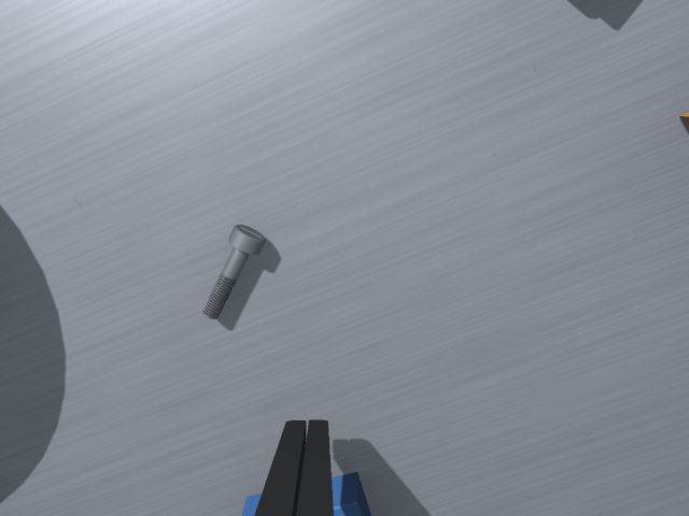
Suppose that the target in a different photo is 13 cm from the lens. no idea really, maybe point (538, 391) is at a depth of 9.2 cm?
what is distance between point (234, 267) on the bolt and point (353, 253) 4 cm.
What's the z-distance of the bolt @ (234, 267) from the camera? 17.6 cm.
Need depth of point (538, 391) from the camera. 19.6 cm.
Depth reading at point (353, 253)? 18.3 cm.
